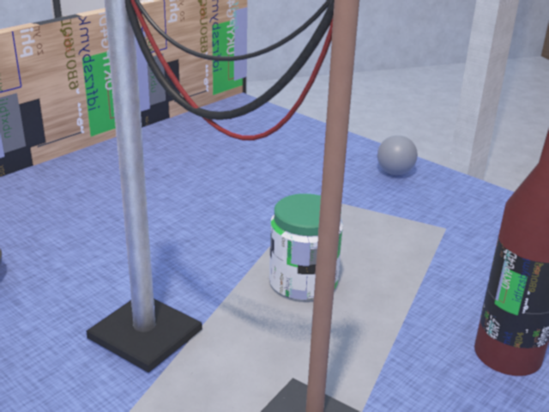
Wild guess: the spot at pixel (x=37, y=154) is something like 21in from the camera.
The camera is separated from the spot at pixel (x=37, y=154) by 46.1in.
